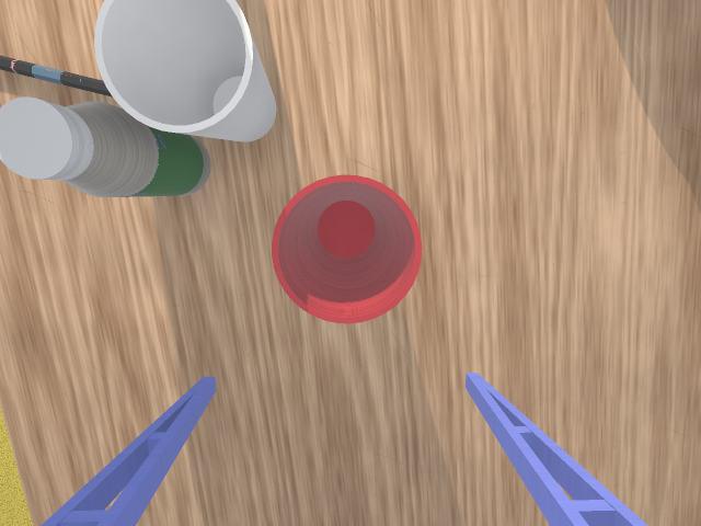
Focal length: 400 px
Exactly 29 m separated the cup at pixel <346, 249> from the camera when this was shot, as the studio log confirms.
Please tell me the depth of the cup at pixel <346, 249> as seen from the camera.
About 29.2 centimeters, going by the photo. Is 29 m a typo?
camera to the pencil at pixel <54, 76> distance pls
Somewhere near 26.5 centimeters.
